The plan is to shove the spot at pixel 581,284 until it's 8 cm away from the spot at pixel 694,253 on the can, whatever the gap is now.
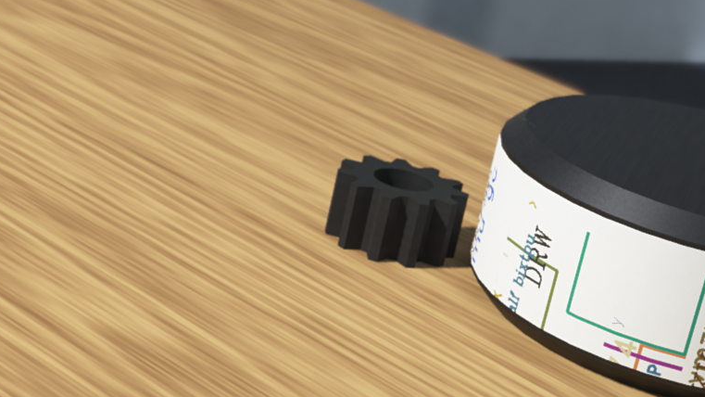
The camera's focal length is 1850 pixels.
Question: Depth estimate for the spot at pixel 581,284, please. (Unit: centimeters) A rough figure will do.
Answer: Close to 34 cm.

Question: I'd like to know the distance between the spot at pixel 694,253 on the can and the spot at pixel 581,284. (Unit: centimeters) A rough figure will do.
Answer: Estimated: 2 cm.

